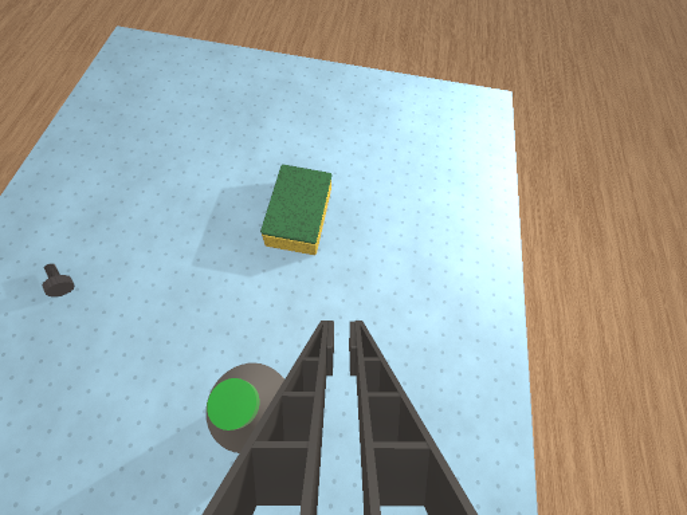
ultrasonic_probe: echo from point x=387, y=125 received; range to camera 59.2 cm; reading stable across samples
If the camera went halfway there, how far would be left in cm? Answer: 29.6 cm
